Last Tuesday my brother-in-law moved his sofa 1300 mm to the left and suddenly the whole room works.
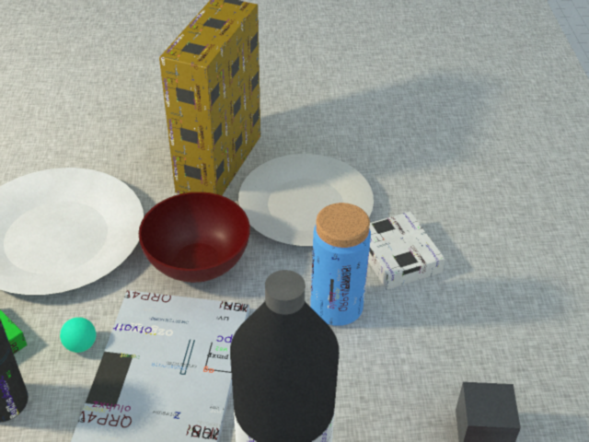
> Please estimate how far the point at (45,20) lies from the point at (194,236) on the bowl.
610 mm
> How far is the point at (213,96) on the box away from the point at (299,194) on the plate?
199 mm
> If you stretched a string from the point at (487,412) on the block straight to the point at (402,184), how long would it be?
406 mm
